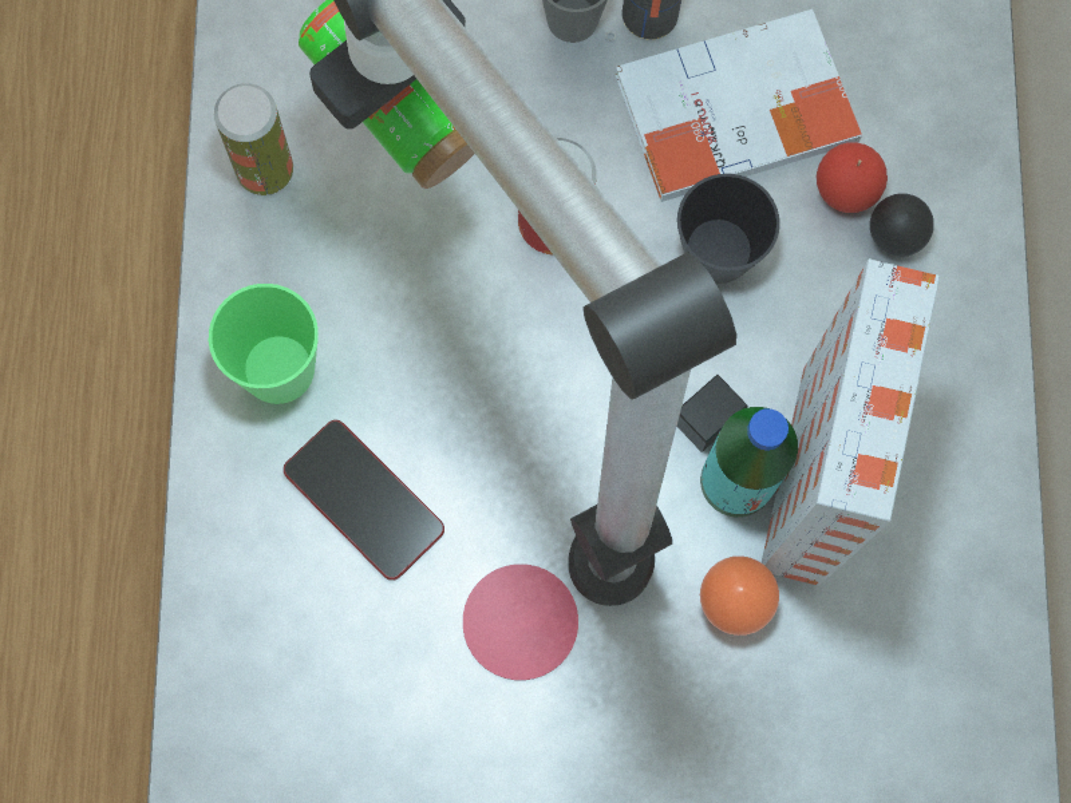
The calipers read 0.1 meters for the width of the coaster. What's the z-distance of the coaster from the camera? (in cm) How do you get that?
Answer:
Actual span: about 10.0 cm (as stated)
Edge pixels: (462, 621), (577, 621)
Span in the image = 577 - 462 = 115 px
Focal length: about 1810 px
Distance = focal length * actual span / span in the image = 1810 * 10.0 / 115 = 157.4 cm
